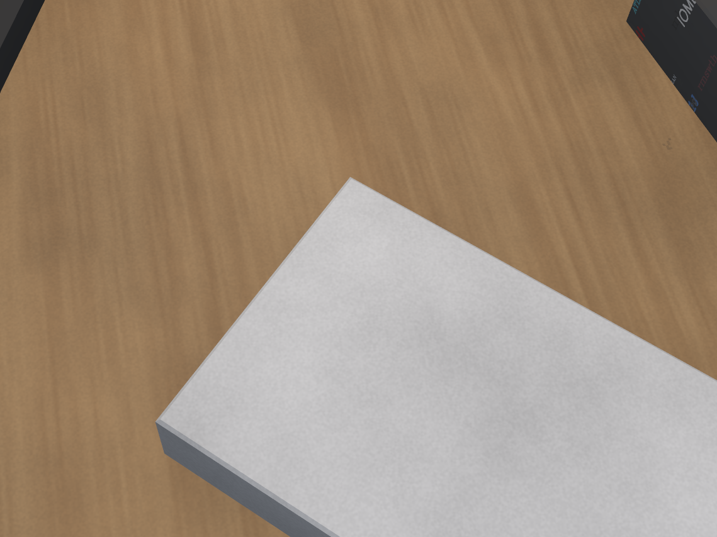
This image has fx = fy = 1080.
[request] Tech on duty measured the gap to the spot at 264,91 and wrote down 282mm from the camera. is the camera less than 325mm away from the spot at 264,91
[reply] yes
